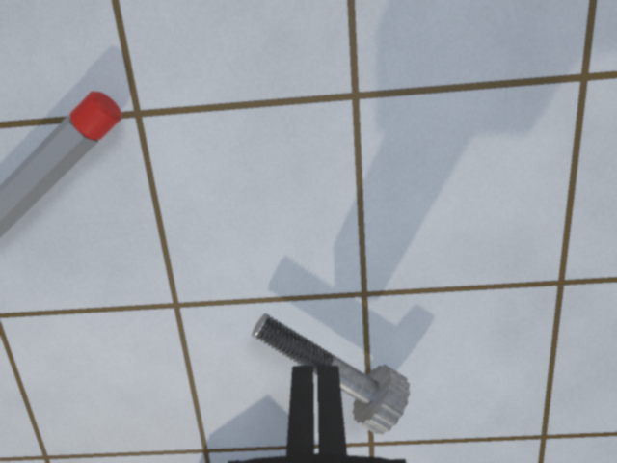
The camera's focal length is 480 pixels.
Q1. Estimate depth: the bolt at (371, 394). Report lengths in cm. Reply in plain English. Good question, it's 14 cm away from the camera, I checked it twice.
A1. It's 14 cm, as stated.

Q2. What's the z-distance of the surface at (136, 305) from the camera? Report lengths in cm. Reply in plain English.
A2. 14.7 cm from the camera.

